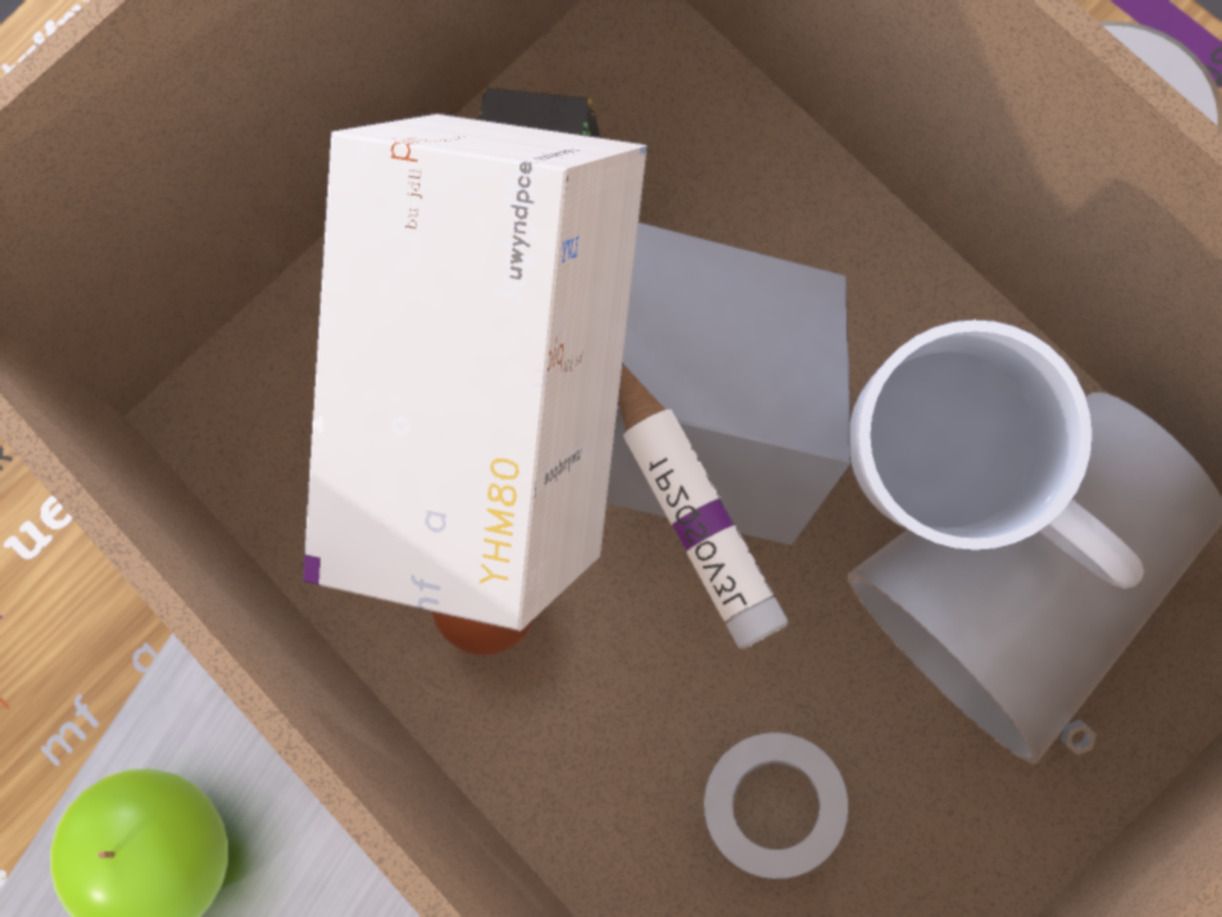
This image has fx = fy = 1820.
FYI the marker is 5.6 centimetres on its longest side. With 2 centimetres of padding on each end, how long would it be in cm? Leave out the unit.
9.6
